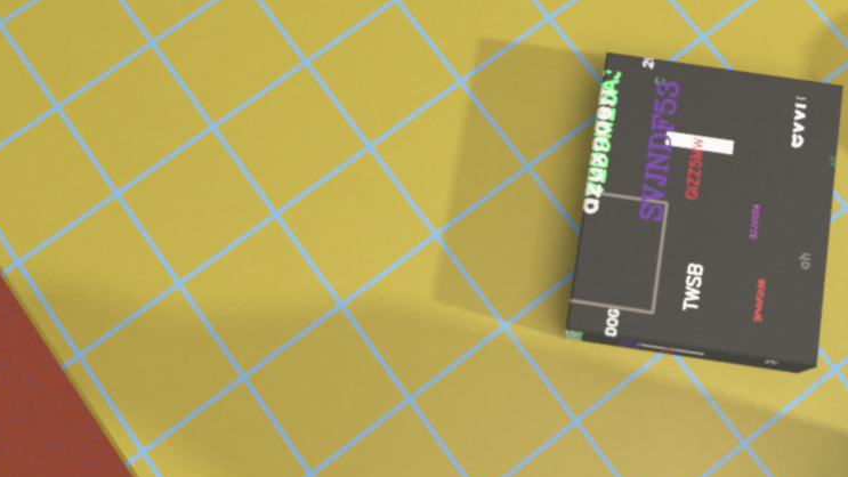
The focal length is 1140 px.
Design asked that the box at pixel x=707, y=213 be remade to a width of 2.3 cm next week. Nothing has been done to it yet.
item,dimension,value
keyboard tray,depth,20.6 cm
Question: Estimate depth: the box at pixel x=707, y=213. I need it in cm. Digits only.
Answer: 34.3

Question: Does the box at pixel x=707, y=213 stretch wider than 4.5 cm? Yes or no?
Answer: yes

